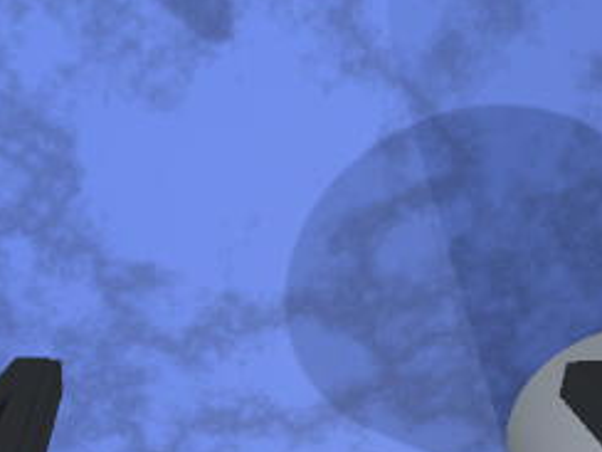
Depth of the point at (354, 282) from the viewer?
17.9 cm
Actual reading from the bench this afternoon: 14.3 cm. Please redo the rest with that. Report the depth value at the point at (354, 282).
14.3 cm
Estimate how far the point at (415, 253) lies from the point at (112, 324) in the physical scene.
6.5 cm
